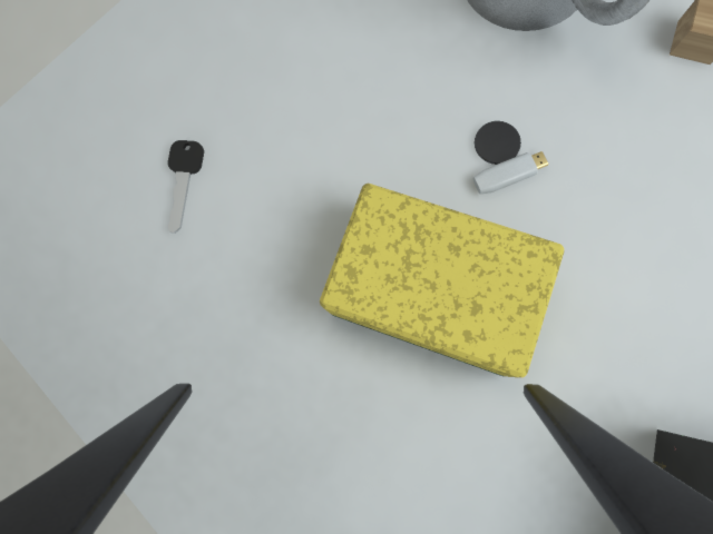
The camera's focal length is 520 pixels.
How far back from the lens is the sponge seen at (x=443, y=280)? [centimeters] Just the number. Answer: 22.2
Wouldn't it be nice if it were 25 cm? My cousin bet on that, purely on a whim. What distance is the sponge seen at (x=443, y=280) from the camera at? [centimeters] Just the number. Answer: 22.2
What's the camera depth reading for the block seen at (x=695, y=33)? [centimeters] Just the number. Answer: 25.5
